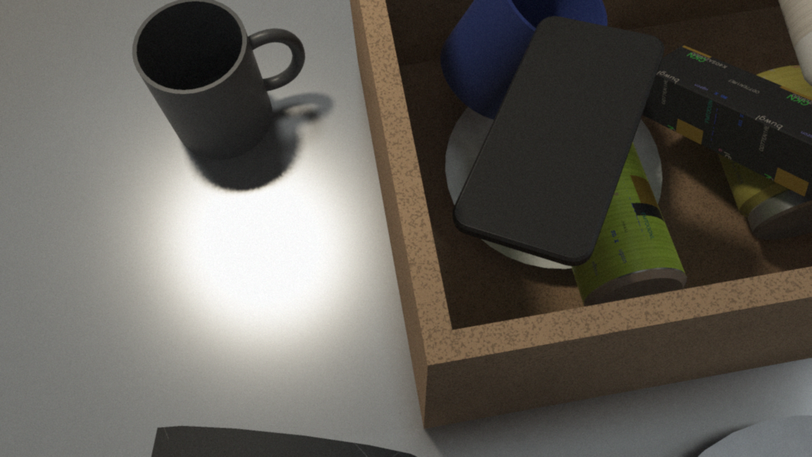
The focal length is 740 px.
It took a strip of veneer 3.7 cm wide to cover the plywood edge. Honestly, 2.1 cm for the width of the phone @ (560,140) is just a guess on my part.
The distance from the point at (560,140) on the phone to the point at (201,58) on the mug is 32 cm.
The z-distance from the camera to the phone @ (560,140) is 39.1 cm.
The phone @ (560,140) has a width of 7.3 cm.
